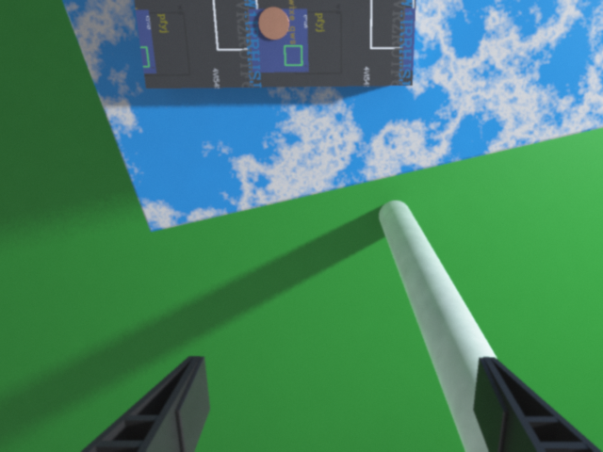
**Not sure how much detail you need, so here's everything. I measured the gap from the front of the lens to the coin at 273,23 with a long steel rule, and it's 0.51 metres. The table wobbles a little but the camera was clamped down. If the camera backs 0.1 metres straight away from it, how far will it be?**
0.61 metres

